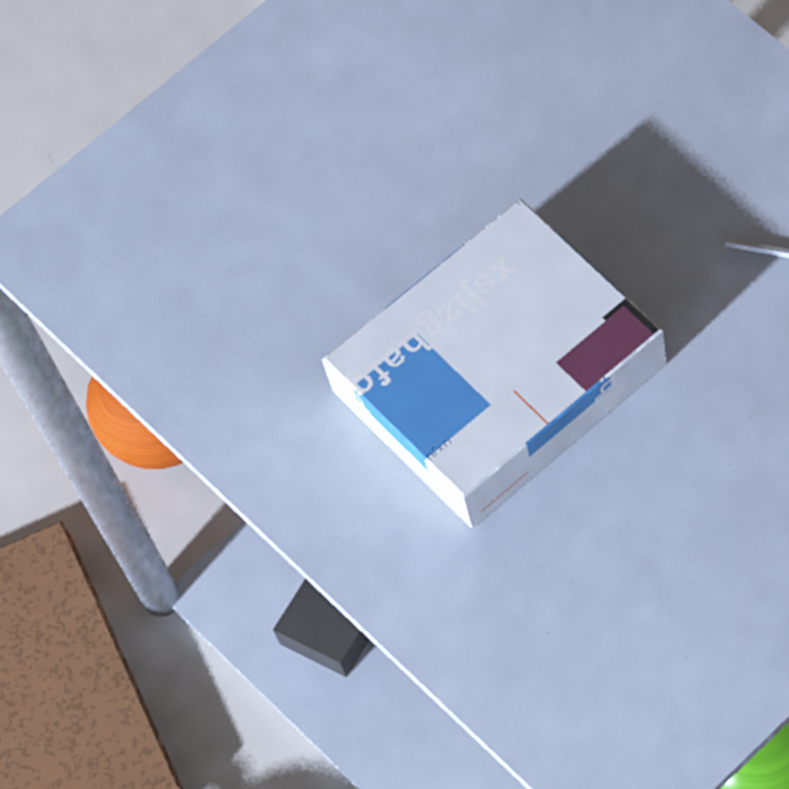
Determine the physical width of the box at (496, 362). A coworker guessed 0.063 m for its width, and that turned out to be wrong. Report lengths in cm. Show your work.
Distance from the camera ≈ 91.2 cm
Opposite edges: (392, 447), (599, 272)
Apparent span = sqrt((599 - 392)^2 + (447 - 272)^2) = 271 px
Focal length ≈ 2700 px
Real span = distance from the camera * apparent span / focal length = 91.2 * 271 / 2700 = 9.2 cm
